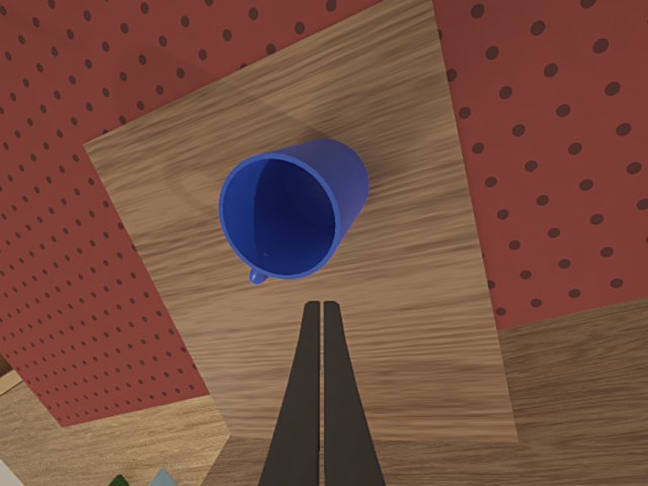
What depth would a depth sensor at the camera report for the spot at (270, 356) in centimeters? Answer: 38.4
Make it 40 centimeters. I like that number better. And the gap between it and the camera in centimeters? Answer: 38.4
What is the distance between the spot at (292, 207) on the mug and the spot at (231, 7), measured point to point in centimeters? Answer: 16.6
